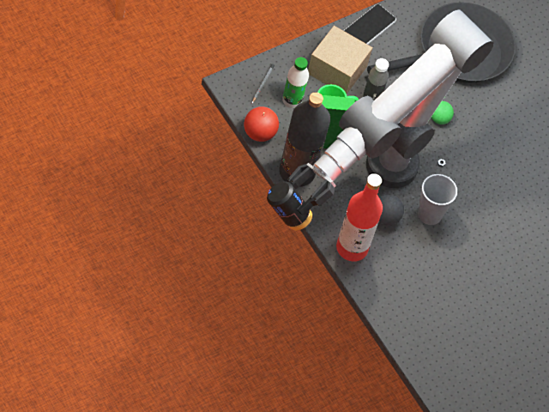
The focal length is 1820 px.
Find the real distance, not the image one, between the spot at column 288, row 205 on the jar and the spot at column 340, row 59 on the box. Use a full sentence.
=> In the real scene, the spot at column 288, row 205 on the jar and the spot at column 340, row 59 on the box are separated by 0.53 m, point to point.
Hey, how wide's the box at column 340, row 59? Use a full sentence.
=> The box at column 340, row 59 has a width of 0.13 m.
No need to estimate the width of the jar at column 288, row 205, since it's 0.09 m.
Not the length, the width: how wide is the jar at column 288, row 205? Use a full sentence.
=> Edge to edge, the jar at column 288, row 205 spans 0.09 m.
